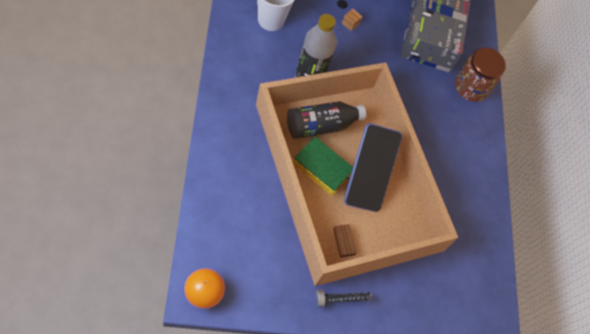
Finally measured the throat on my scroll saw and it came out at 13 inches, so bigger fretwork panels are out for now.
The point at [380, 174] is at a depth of 50.2 inches.
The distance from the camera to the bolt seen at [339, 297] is 46.8 inches.
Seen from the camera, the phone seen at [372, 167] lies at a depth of 49.9 inches.
